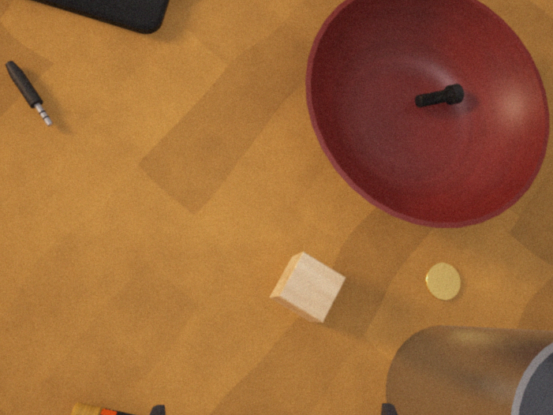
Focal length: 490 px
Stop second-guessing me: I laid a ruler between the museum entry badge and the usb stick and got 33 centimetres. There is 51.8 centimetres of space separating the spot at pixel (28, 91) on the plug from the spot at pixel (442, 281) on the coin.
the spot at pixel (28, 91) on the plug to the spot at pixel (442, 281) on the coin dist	51.8 centimetres
